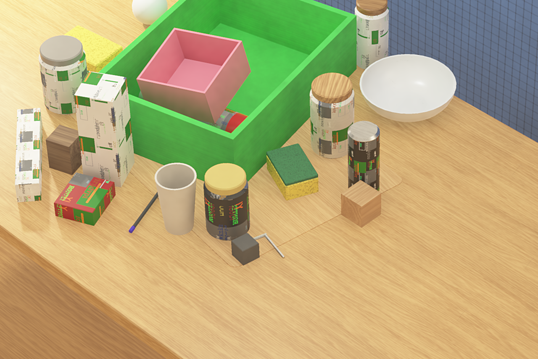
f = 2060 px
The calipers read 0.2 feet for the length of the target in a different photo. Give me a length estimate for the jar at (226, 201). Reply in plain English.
The overall length of the jar at (226, 201) works out to 0.4 feet.
